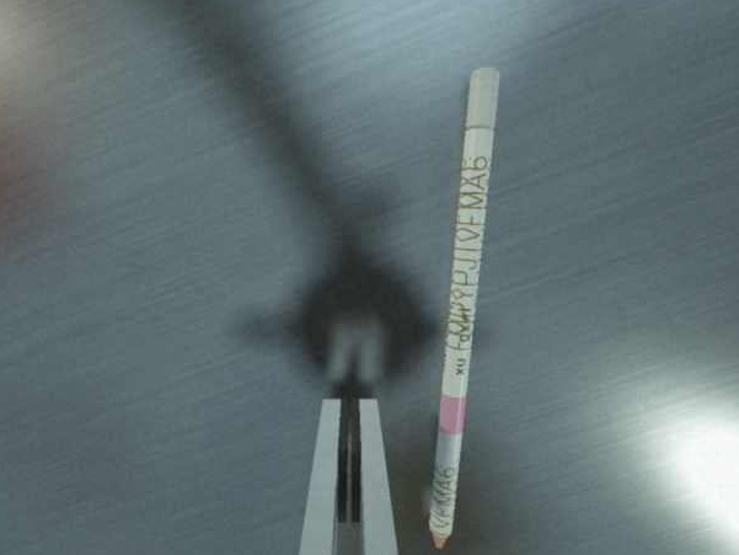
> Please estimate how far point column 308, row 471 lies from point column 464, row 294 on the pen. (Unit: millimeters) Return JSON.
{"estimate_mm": 77}
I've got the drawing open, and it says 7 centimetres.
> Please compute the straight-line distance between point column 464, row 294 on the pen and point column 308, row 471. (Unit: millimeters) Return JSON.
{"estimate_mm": 70}
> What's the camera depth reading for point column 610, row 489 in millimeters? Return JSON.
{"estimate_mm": 113}
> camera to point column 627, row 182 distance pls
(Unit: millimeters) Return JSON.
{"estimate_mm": 97}
